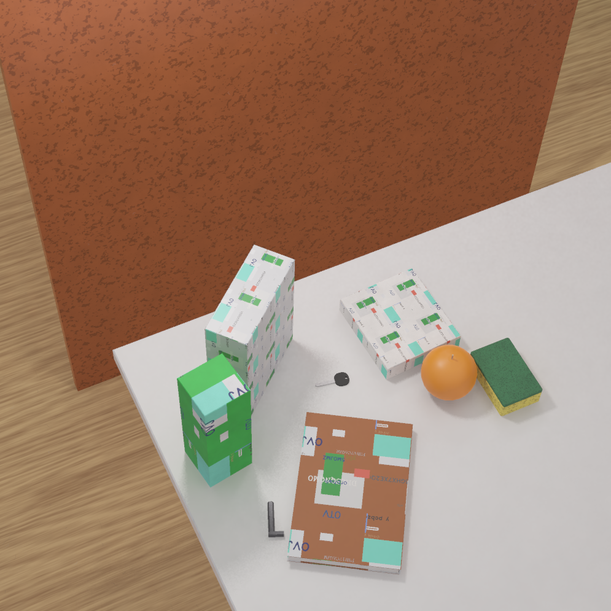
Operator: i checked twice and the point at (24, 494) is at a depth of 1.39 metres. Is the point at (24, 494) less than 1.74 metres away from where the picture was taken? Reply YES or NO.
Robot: YES
